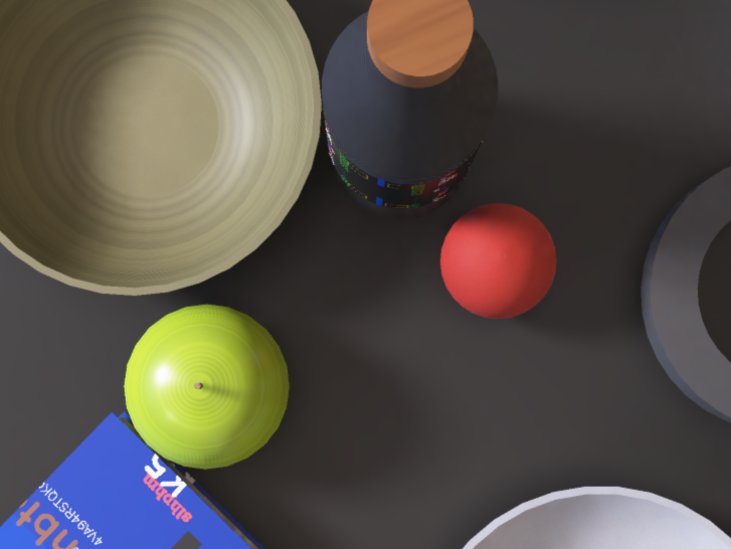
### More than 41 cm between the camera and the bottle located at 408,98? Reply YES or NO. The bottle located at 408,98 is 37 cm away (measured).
NO.

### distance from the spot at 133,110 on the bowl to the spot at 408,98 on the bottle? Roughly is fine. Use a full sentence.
The Euclidean distance from the spot at 133,110 on the bowl to the spot at 408,98 on the bottle measures 17 cm.

